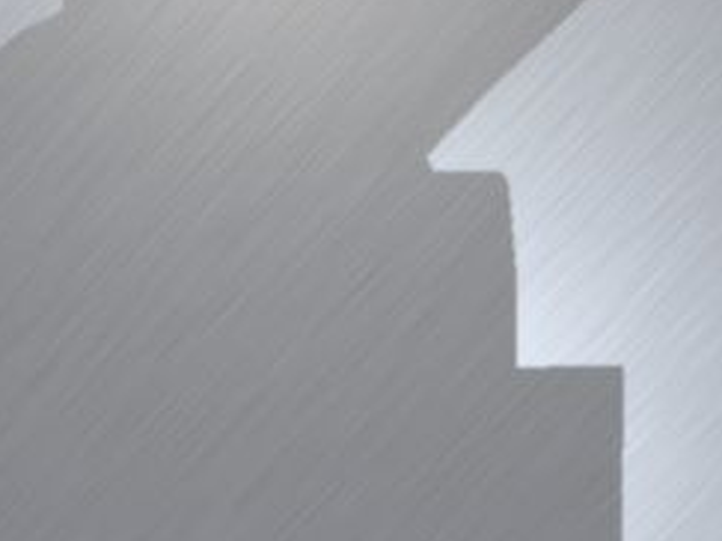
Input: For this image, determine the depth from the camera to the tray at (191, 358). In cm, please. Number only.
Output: 15.3
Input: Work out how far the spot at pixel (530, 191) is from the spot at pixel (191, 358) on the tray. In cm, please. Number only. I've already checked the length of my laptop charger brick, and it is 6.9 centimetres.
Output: 6.1
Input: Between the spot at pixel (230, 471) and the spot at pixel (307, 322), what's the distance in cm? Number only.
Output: 2.8
